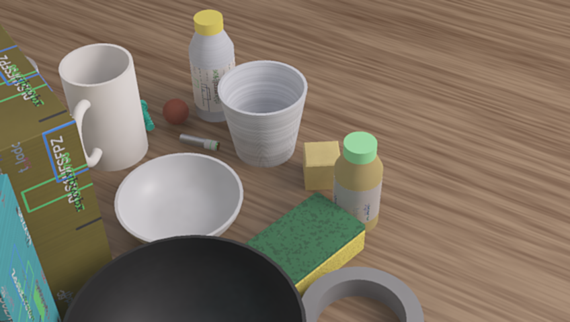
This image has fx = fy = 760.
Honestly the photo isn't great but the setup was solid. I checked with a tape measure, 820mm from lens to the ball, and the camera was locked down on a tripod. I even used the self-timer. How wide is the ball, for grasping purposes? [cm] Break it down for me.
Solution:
Distance ≈ 82.0 cm (as stated)
Edges: (162, 111), (188, 111)
Span in the image = 188 - 162 = 26 px
Physical span = distance × span in the image / focal length = 82.0 × 26 / 760 = 2.8 cm
